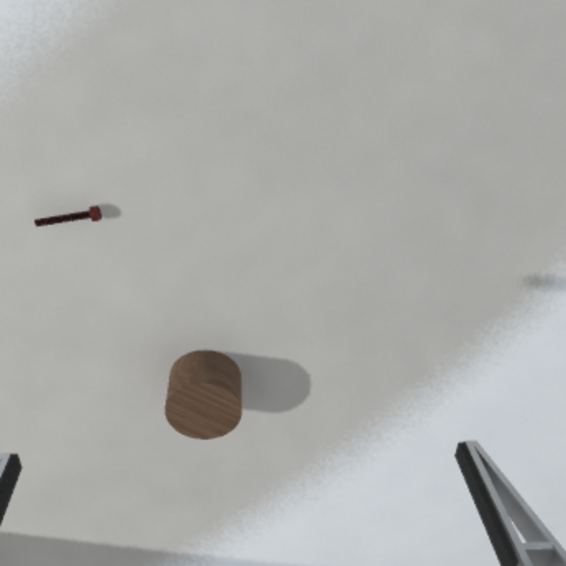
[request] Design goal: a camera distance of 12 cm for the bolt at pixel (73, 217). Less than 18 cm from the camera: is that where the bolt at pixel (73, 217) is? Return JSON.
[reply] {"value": false}
